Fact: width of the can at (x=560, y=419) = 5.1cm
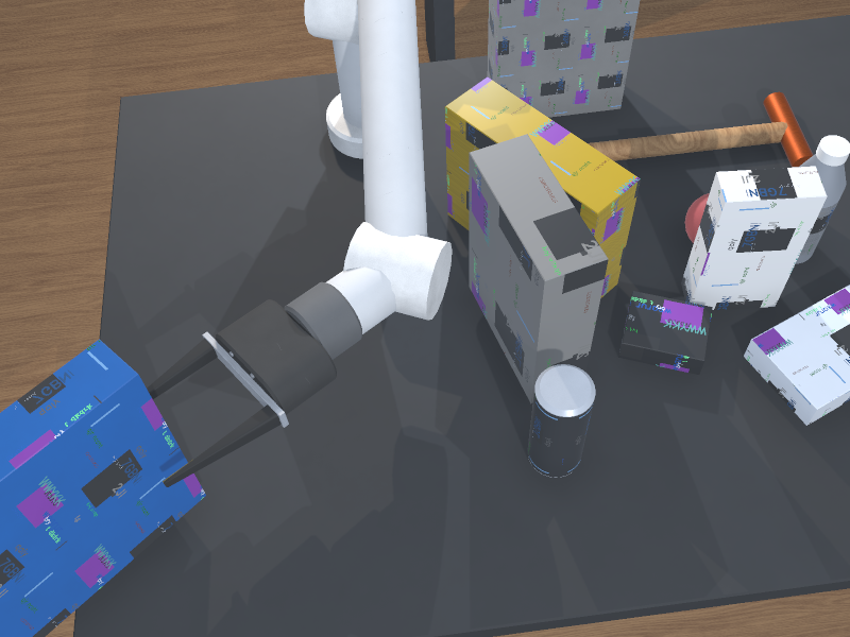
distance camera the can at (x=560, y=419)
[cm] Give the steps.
Actual size ≈ 5.1 cm (as stated)
Opposite edges: (531, 417), (588, 424)
Size in pixels = √((588 − 531)² + (424 − 417)²) = 57 px
Focal length ≈ 940 px
Distance from the camera = focal length × actual size / size in pixels = 940 × 5.1 / 57 = 84.1 cm
